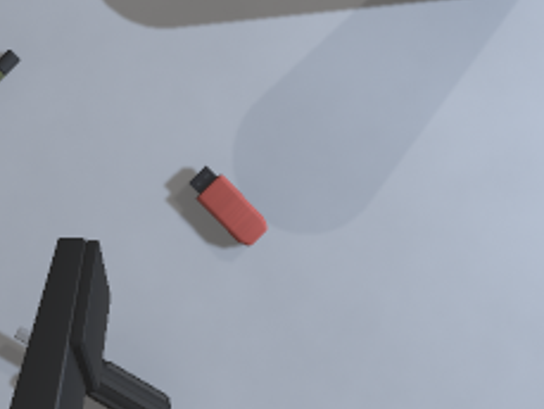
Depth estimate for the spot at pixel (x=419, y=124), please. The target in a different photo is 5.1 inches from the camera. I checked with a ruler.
around 14.7 inches
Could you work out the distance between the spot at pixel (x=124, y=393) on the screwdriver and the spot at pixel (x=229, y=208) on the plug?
around 4.5 inches
